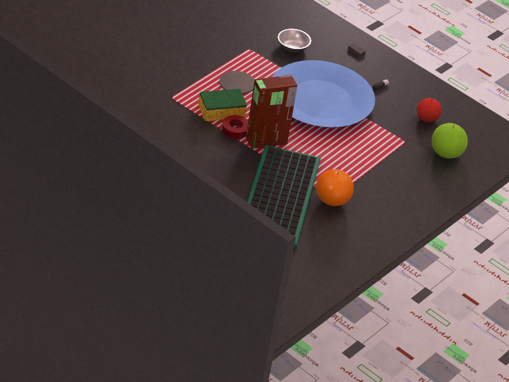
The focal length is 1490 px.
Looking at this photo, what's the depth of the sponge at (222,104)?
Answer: 3.43 meters.
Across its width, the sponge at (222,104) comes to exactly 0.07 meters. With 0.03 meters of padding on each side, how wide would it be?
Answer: 0.13 meters.
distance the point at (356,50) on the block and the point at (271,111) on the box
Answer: 0.46 meters.
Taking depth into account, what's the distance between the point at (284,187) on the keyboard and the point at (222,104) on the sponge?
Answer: 0.28 meters.
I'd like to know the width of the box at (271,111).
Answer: 0.1 meters.
